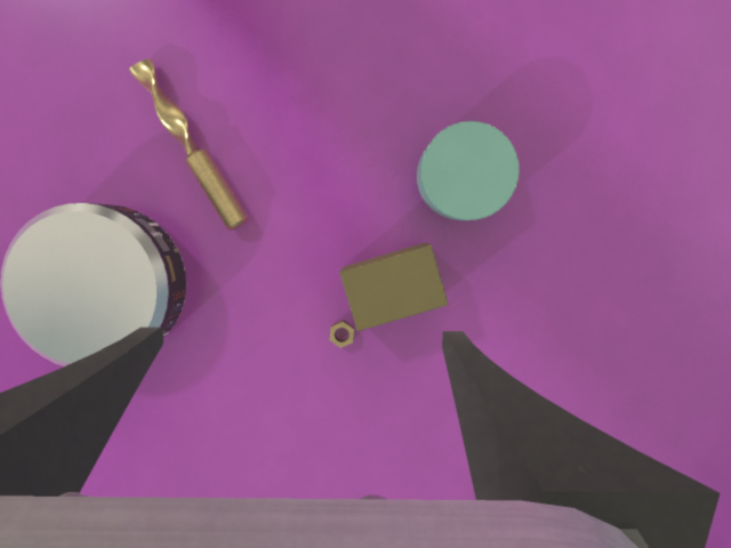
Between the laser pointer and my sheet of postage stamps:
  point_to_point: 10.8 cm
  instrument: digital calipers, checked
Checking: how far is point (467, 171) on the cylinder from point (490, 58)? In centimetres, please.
Roughly 7 centimetres.
